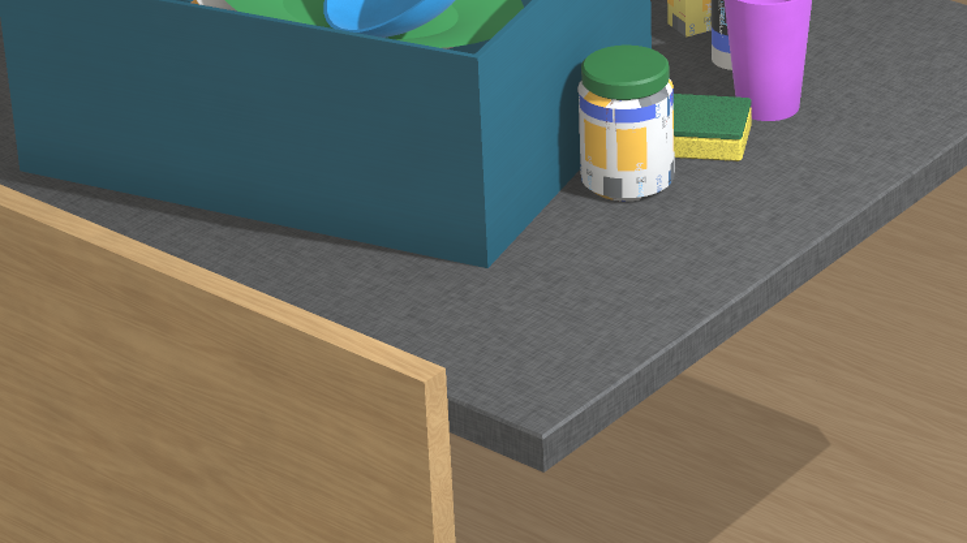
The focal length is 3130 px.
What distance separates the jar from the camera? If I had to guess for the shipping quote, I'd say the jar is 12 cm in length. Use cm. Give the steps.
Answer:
Real span ~ 11.6 cm
Edges: (625, 46), (627, 200)
Apparent span = sqrt((627 - 625)**2 + (200 - 46)**2) = 154 px
Distance from the camera = focal length * real span / apparent span = 3130 * 11.6 / 154 = 235.8 cm
